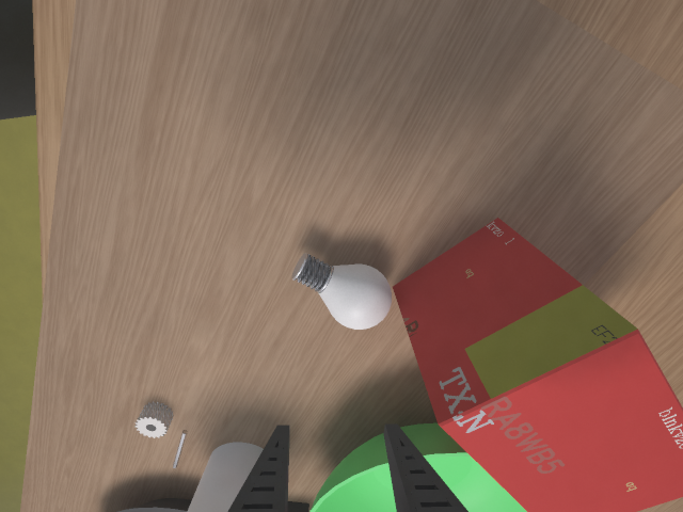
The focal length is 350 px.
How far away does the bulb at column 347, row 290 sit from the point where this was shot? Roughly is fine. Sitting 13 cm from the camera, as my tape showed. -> 13 cm
